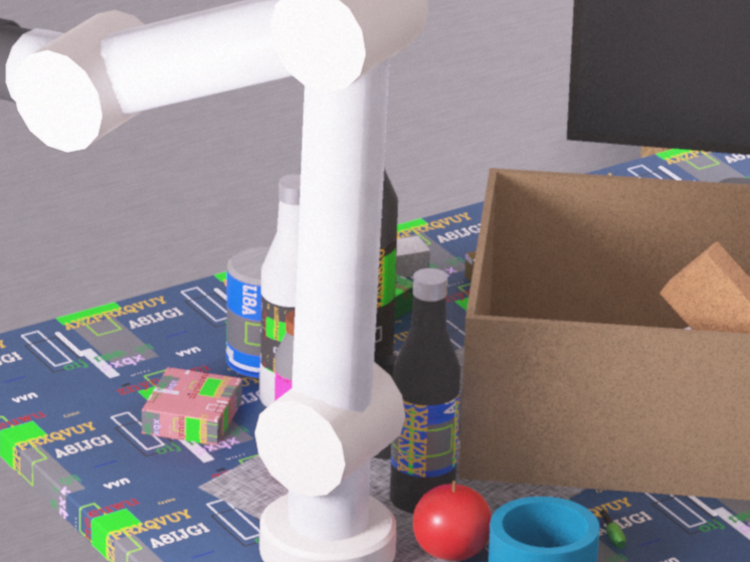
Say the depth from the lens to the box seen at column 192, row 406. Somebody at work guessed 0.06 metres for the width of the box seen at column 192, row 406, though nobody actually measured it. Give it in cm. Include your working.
Physical span ≈ 8.2 cm
Edge pixels: (147, 399), (234, 412)
Span in the image = √((234 - 147)² + (412 - 399)²) = 88 px
Focal length ≈ 4300 px
Depth = focal length · physical span / span in the image = 4300 · 8.2 / 88 = 400.7 cm
